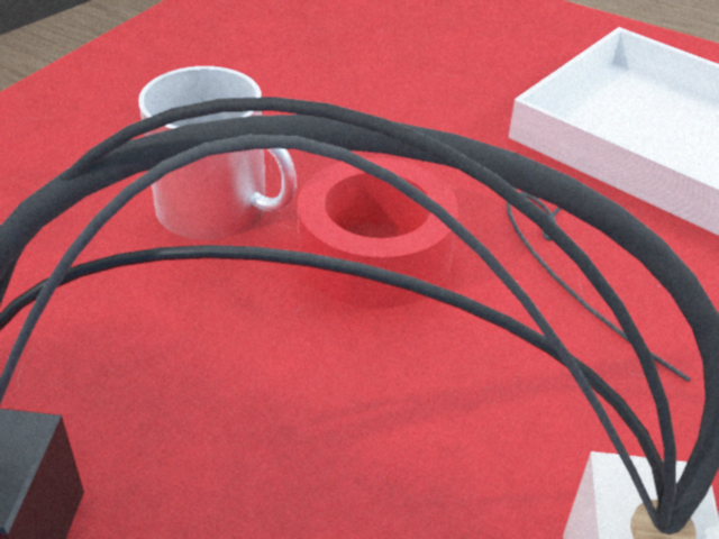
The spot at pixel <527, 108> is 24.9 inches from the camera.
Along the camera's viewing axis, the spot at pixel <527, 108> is 24.9 inches out.
